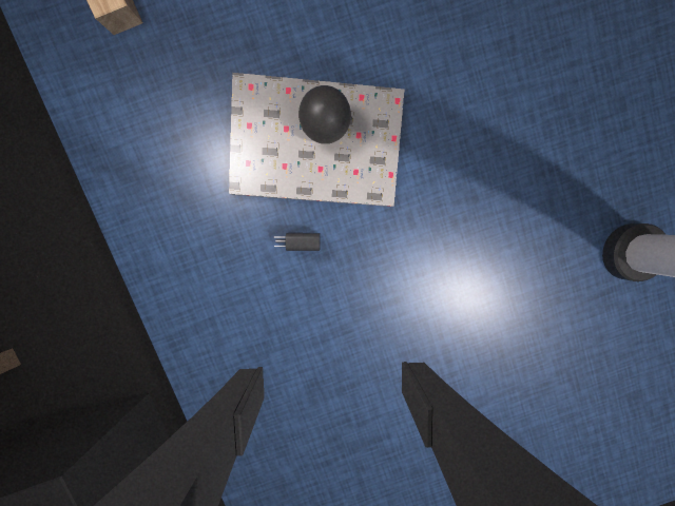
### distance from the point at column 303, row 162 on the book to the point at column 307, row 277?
Approximately 16.8 cm.

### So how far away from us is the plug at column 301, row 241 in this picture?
Estimated at 36.6 cm.

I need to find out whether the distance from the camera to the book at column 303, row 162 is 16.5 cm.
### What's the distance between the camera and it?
I'd estimate 38 cm.

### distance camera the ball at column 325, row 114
31.2 cm or so.

